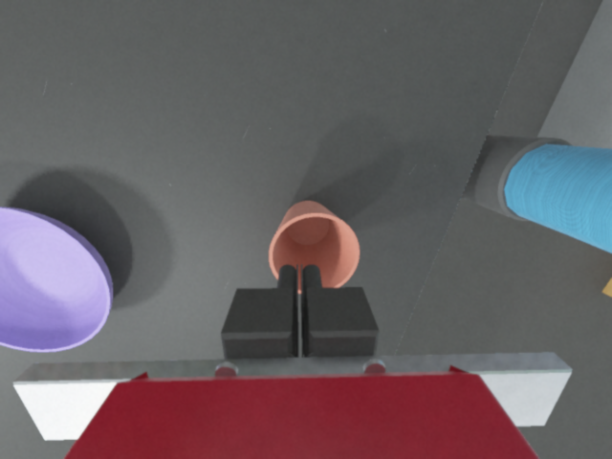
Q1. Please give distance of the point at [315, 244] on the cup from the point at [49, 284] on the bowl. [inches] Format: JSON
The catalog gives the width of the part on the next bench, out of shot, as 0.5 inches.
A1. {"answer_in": 12.1}

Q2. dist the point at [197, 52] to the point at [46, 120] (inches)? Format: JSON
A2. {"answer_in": 6.2}

